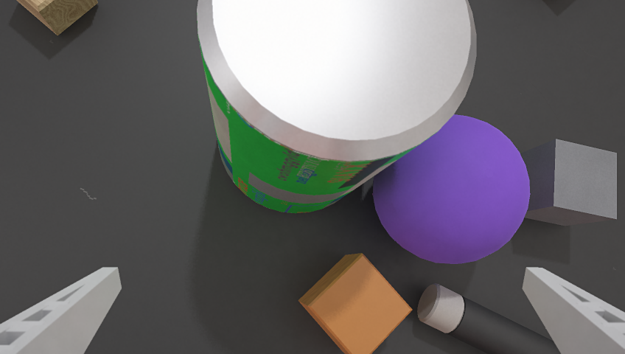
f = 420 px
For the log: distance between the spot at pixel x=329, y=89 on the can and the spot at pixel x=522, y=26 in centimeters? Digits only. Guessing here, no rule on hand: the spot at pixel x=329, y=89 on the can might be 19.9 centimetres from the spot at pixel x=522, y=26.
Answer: 20.3
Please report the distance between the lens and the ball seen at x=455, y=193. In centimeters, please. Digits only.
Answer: 15.3
